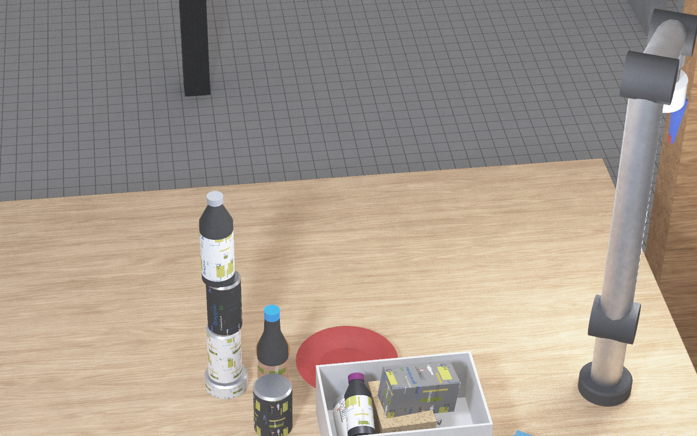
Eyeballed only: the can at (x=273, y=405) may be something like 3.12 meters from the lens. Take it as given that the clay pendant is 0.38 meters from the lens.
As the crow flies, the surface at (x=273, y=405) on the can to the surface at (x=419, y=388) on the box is 0.28 meters.
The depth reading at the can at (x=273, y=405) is 3.16 meters.
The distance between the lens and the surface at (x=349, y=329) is 3.44 meters.
